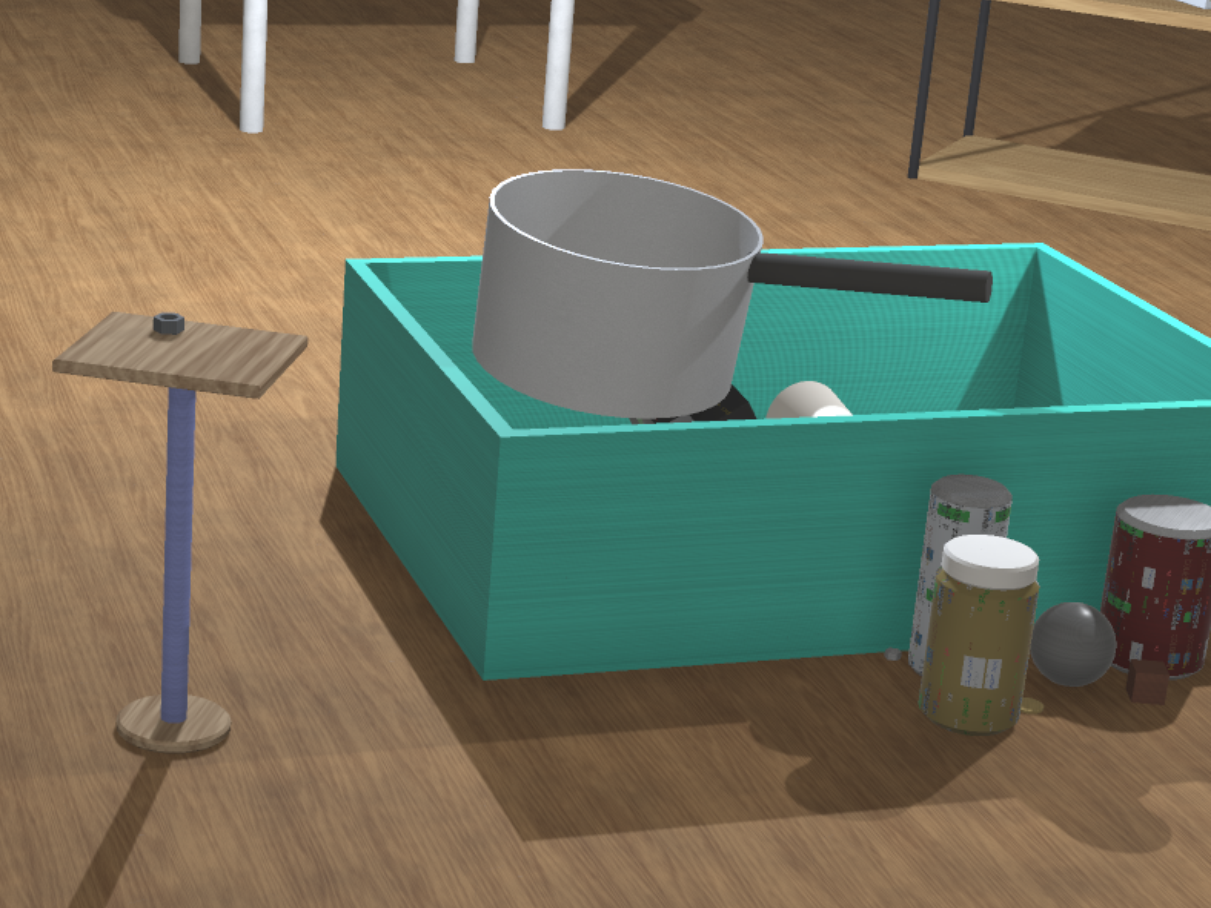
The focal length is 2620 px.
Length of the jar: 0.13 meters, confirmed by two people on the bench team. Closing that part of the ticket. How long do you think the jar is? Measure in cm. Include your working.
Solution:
Physical size ~ 13.0 cm, as given
Answer: 13.0 cm
